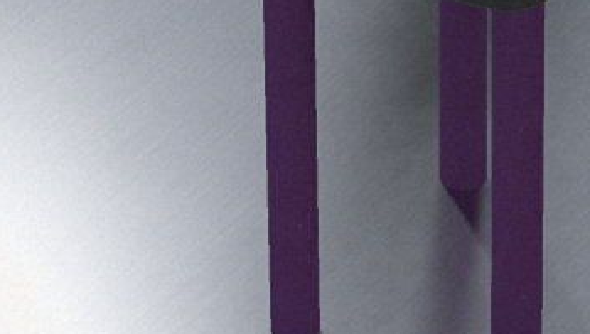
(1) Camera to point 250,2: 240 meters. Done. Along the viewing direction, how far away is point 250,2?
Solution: It looks closer to 1.79 meters, so I'd double-check that 240 meters.
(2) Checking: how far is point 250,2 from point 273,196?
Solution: about 0.22 meters
